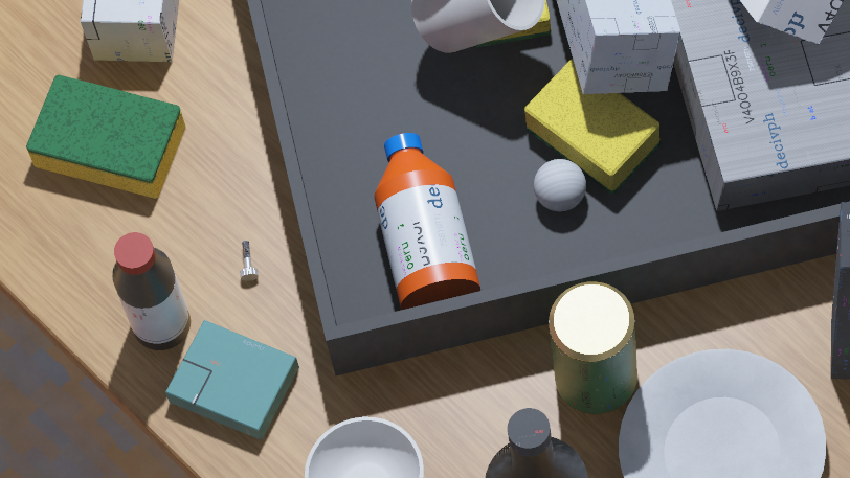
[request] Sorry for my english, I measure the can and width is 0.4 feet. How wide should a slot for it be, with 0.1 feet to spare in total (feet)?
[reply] It works out to 0.5 feet.
